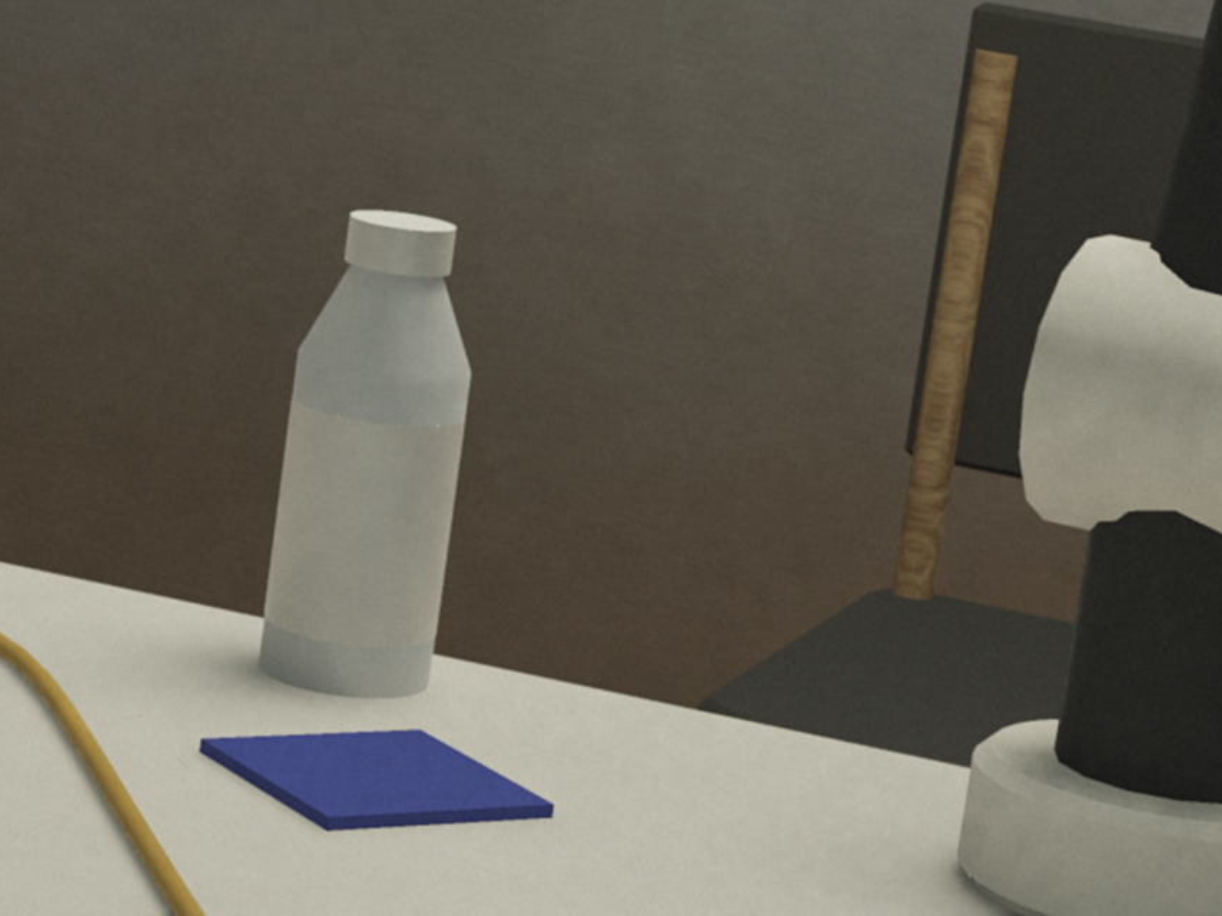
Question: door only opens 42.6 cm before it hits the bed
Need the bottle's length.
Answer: 13.7 cm

